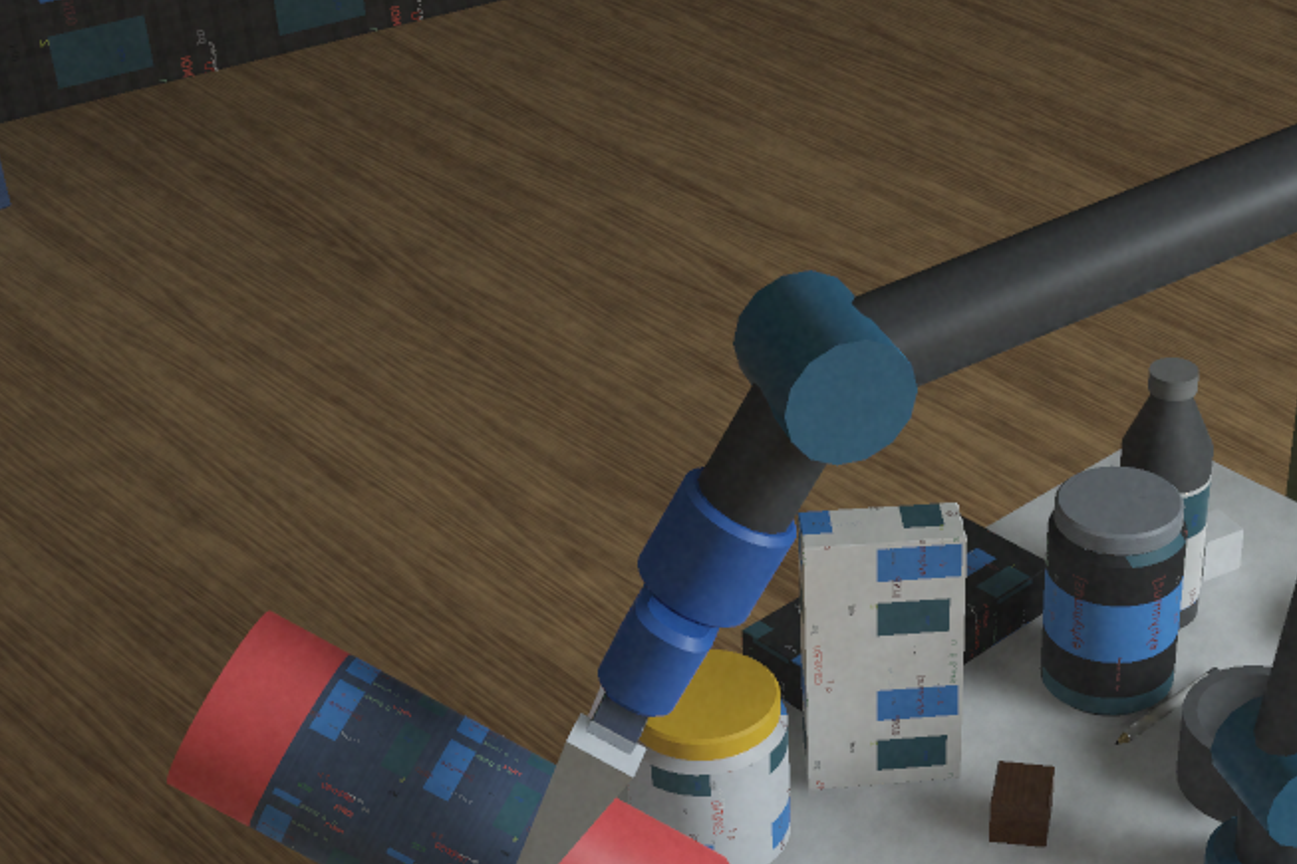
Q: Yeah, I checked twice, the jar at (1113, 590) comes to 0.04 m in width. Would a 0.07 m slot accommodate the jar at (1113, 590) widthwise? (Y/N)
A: Y.
